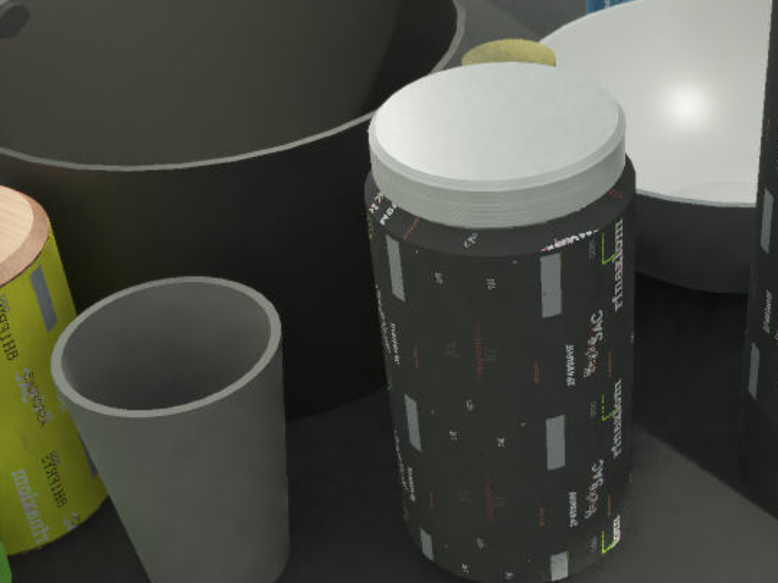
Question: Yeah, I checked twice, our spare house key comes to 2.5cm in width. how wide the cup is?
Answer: 6cm.

